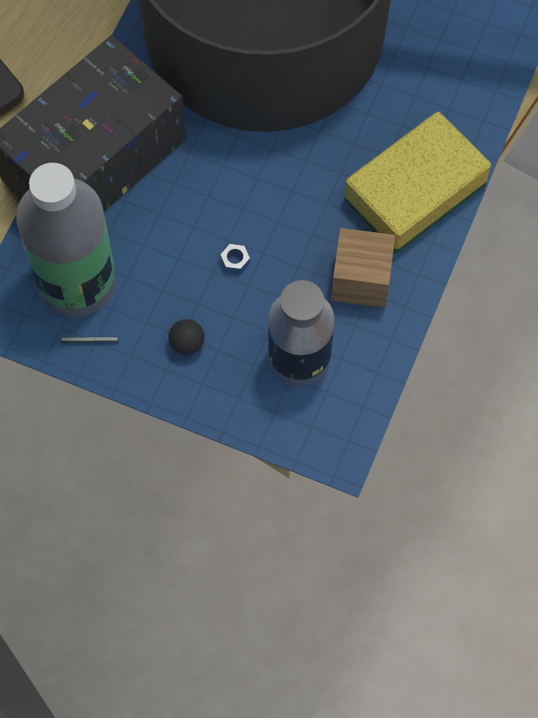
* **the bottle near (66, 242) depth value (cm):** 114
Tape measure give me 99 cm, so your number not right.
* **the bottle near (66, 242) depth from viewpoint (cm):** 99
